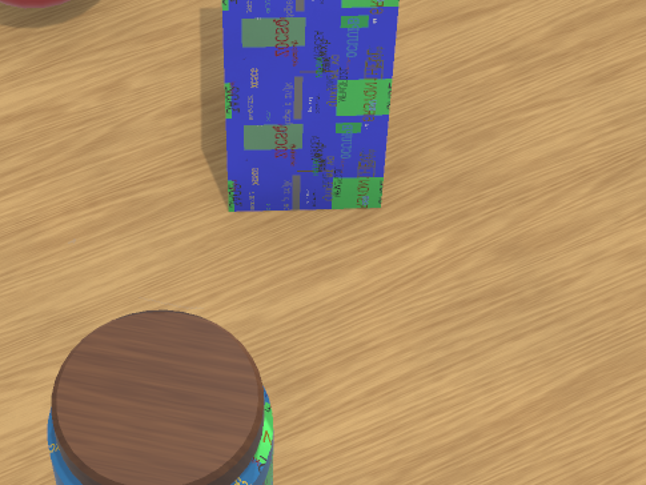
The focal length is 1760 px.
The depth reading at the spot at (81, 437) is 58.5 cm.
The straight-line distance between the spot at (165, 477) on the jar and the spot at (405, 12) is 36.5 cm.
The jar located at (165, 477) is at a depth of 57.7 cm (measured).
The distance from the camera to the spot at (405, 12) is 87.4 cm.
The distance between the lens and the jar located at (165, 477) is 57.7 cm.
